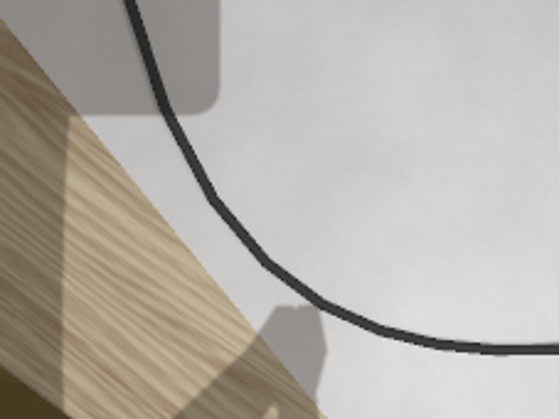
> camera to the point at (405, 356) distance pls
roughly 32 cm
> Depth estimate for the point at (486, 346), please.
roughly 31 cm
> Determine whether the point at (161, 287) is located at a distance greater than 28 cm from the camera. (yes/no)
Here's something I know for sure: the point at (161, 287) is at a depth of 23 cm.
no
